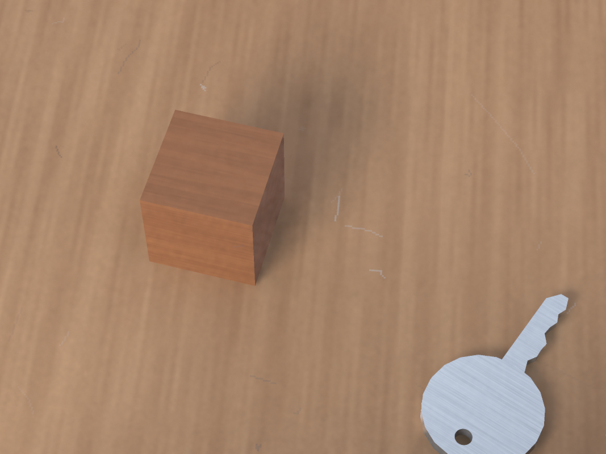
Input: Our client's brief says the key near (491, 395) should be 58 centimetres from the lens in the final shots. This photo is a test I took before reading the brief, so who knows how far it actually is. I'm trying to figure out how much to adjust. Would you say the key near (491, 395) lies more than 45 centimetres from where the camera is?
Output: no
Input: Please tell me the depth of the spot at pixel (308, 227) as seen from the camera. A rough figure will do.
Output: 38 centimetres
